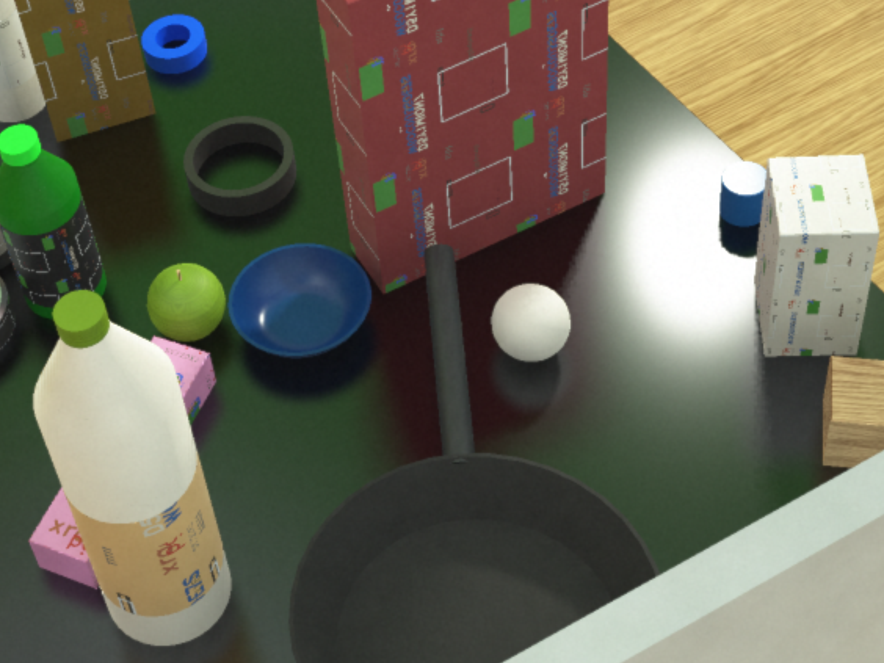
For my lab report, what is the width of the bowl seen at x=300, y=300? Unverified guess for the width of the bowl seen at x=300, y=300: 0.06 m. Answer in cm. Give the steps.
Distance: about 137.9 cm
Edge pixels: (229, 300), (370, 300)
Size in the image = 370 - 229 = 141 px
Focal length: about 1810 px
True size = distance * size in the image / focal length = 137.9 * 141 / 1810 = 10.7 cm
